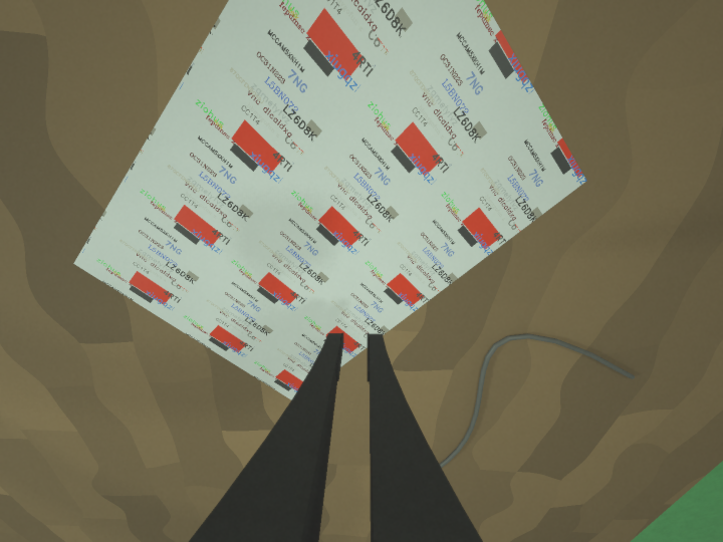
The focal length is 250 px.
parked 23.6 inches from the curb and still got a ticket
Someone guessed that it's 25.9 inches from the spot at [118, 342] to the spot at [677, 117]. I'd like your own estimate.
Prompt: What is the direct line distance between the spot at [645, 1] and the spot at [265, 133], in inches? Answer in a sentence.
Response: The distance from the spot at [645, 1] to the spot at [265, 133] is 8.2 inches.

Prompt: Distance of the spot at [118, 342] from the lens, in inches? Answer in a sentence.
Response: The camera depth at the spot at [118, 342] is 8.7 inches.

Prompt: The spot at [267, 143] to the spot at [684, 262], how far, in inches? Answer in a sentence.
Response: The spot at [267, 143] and the spot at [684, 262] are 12.1 inches apart.

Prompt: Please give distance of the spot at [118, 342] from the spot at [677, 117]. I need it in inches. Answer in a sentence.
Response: The 3D distance between the spot at [118, 342] and the spot at [677, 117] comes to 16.9 inches.

